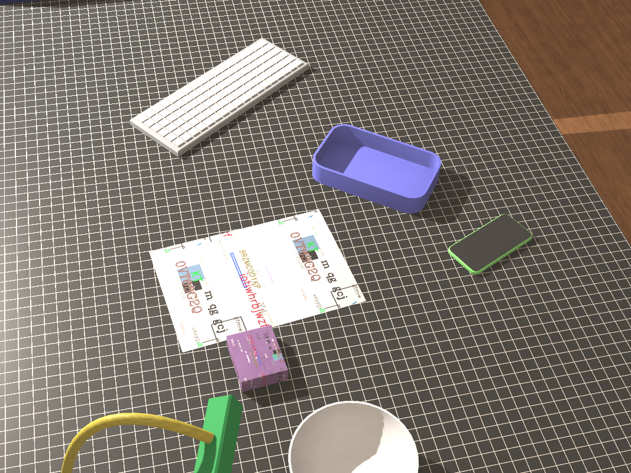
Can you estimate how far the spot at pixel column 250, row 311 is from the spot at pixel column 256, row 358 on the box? 0.11m
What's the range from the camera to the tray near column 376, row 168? 1.6m
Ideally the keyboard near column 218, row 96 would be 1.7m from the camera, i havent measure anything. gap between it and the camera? 1.69m
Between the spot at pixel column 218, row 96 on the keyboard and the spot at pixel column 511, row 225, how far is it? 0.6m
